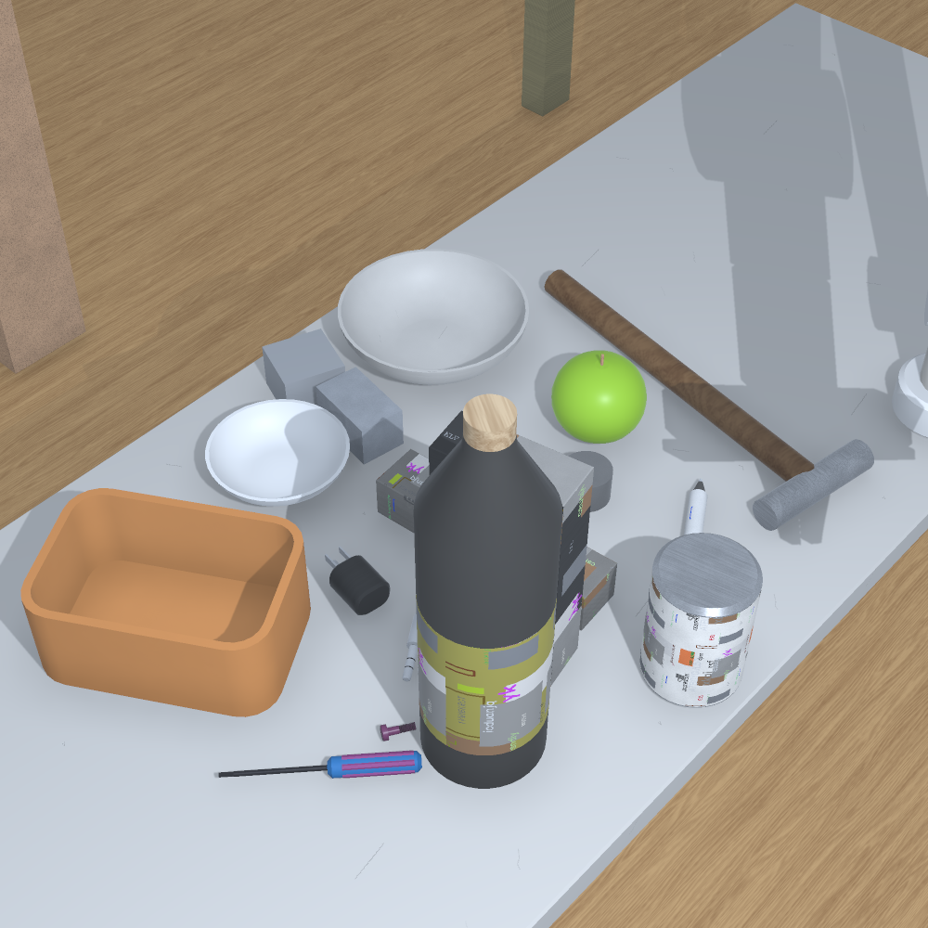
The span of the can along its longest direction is 126 millimetres.
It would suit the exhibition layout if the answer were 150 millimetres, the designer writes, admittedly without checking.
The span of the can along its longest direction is 126 millimetres.
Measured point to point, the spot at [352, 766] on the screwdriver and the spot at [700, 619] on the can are 253 millimetres apart.
